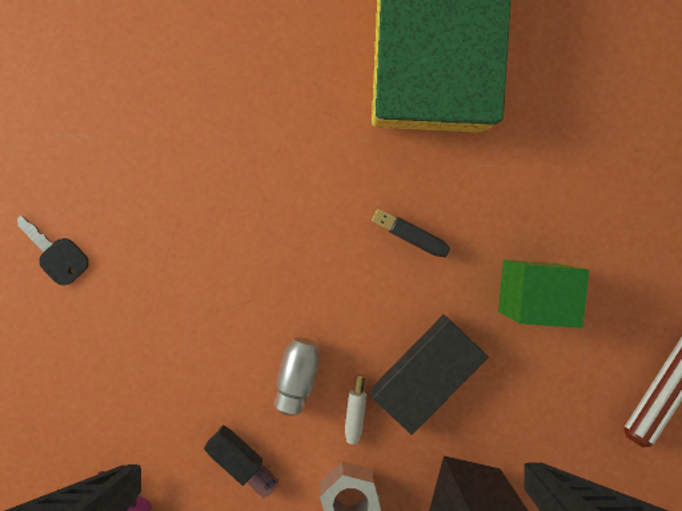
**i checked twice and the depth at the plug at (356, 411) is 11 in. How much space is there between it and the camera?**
11 in

